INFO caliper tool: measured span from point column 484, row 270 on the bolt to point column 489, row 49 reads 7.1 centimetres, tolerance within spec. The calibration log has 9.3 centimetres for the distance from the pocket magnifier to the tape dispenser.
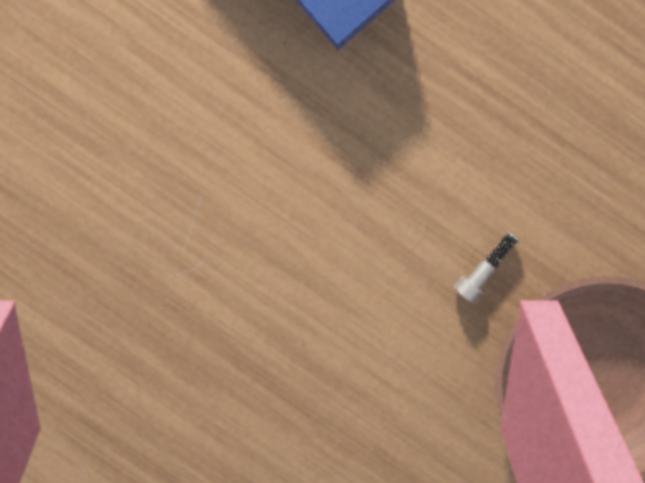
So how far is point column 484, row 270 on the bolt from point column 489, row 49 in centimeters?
7.1
